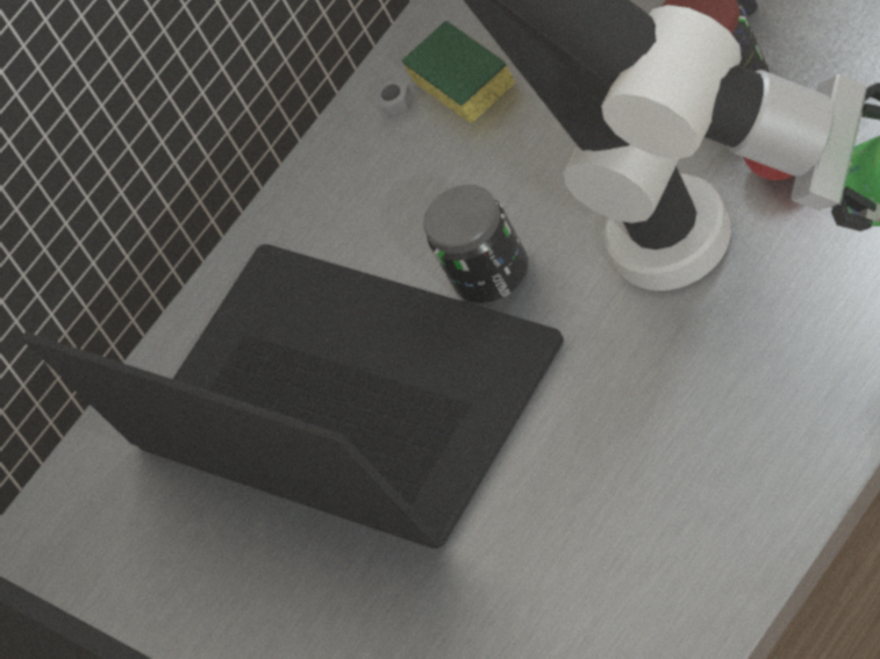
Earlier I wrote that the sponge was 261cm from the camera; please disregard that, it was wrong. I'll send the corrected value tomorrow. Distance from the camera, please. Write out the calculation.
Actual span ≈ 6.9 cm
Edges: (437, 99), (479, 43)
Apparent span = sqrt((479 - 437)^2 + (99 - 43)^2) = 70 px
Focal length ≈ 3650 px
Distance from the camera = focal length * actual span / apparent span = 3650 * 6.9 / 70 = 359.8 cm
